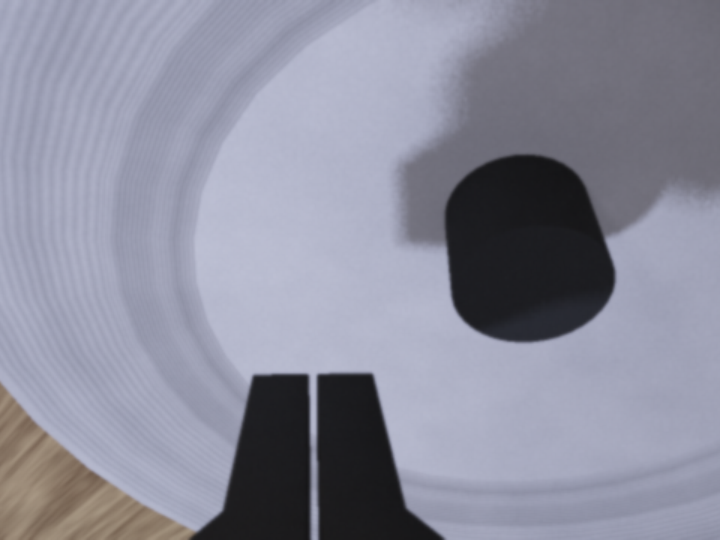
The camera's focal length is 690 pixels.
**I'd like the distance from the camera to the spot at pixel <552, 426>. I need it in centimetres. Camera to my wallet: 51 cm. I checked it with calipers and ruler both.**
17.8

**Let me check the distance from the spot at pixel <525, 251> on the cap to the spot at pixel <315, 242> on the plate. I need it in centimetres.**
4.6

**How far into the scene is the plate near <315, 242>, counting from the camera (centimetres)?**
14.1

